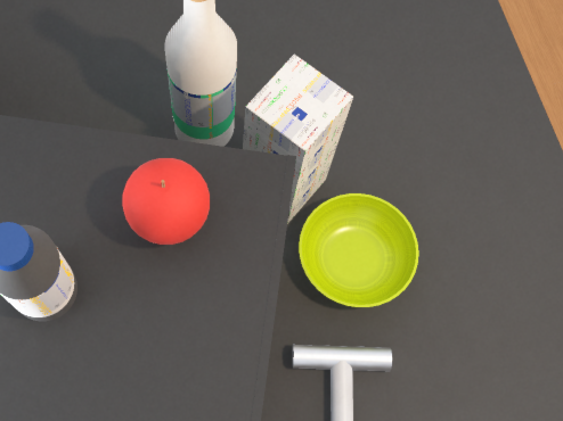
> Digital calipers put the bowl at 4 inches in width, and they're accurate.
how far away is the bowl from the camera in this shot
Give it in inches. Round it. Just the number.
28
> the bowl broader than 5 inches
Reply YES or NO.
NO
